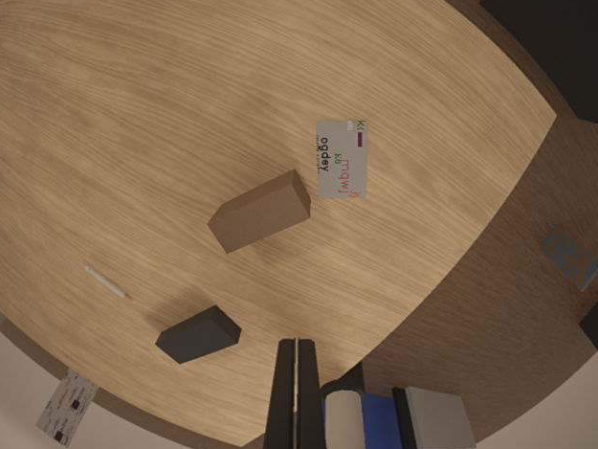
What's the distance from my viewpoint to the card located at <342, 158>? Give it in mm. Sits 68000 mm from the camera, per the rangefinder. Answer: It looks closer to 294 mm, so I'd double-check that 68000 mm.
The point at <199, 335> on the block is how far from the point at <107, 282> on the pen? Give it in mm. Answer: 182 mm
